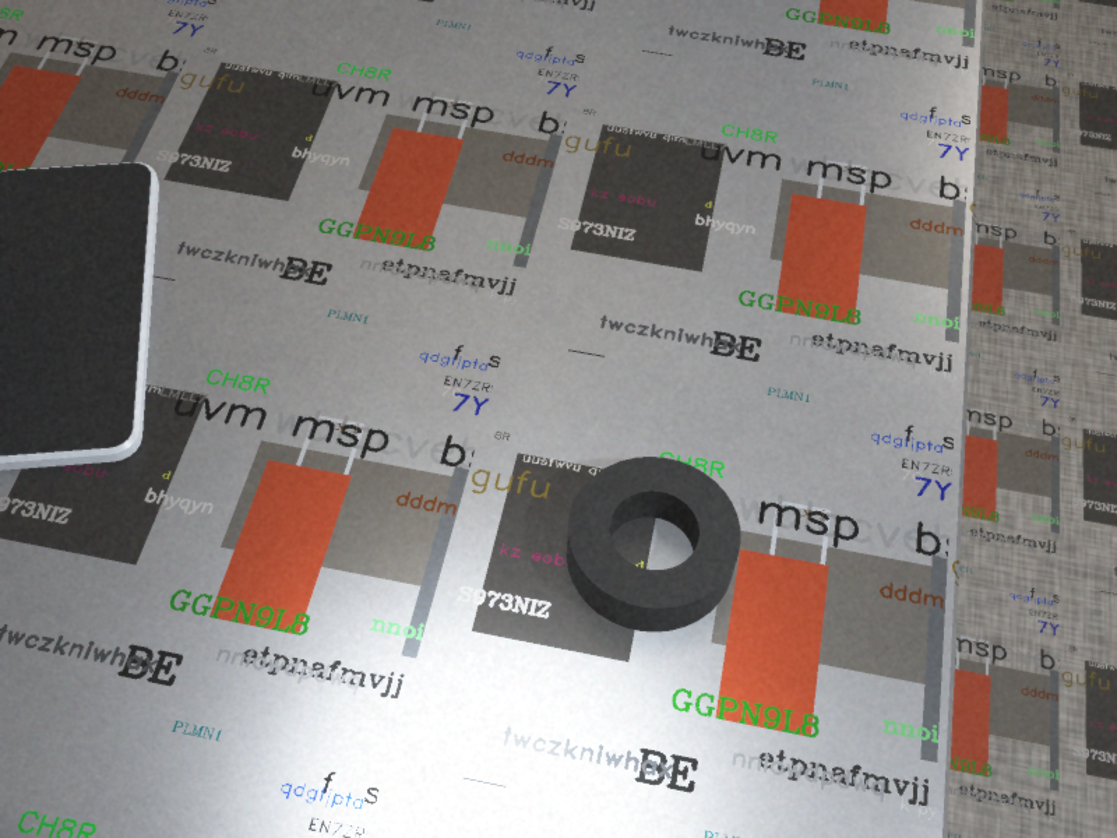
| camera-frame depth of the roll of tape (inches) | 19 |
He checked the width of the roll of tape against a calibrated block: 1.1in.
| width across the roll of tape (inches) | 1.1 |
